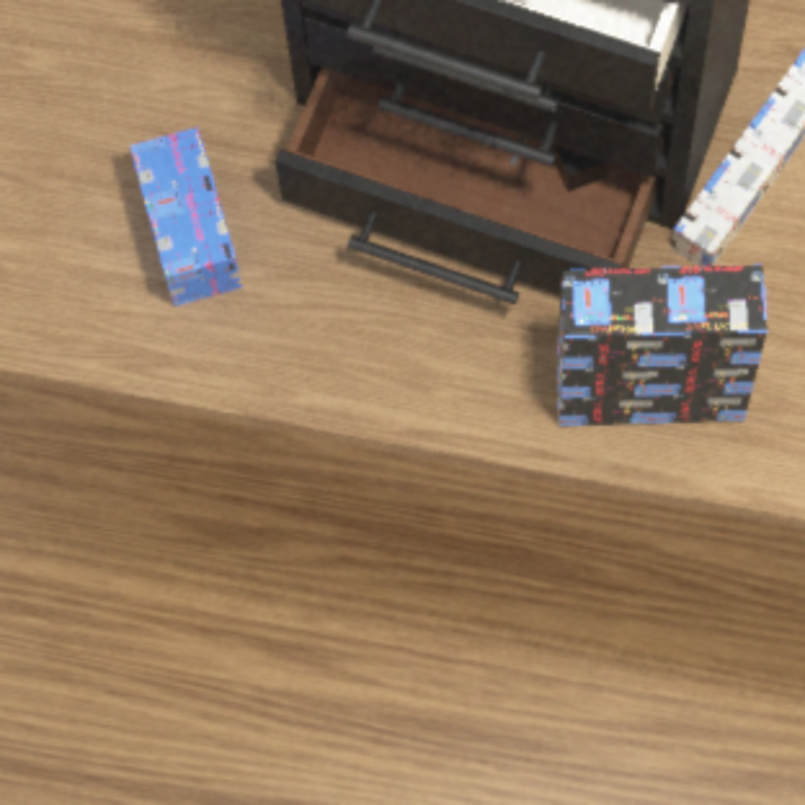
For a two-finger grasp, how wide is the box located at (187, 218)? 0.06 meters
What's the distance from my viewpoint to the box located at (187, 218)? 2.36 meters
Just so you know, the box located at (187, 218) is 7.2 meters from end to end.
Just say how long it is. It looks closer to 0.13 meters, so I'd double-check that 7.2 meters.
